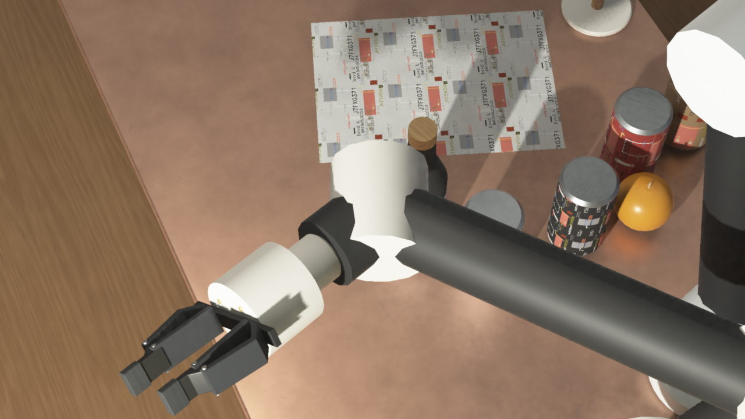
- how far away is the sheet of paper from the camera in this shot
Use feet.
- 5.5 ft
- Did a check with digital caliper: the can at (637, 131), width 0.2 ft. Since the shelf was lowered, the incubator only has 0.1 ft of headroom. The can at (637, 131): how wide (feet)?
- 0.2 ft
